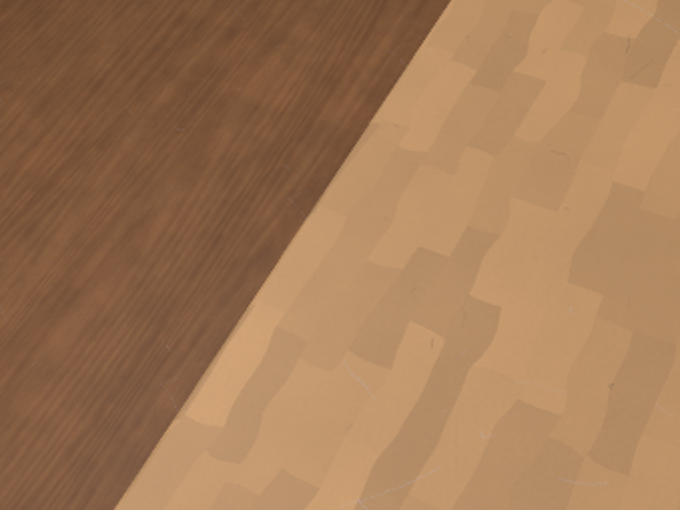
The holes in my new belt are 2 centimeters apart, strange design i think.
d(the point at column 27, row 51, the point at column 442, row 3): 82 centimeters
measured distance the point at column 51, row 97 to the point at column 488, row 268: 137 centimeters
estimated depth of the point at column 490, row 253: 18 centimeters
